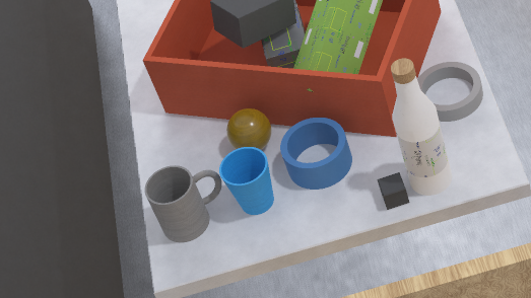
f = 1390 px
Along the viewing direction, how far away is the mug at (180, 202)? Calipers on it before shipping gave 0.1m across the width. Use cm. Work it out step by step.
Physical span ~ 10.0 cm (given)
Opposite edges: (145, 190), (207, 210)
Span in pixels = sqrt((207 - 145)**2 + (210 - 190)**2) = 65 px
Depth = focal length * physical span / span in pixels = 1390 * 10.0 / 65 = 213.8 cm
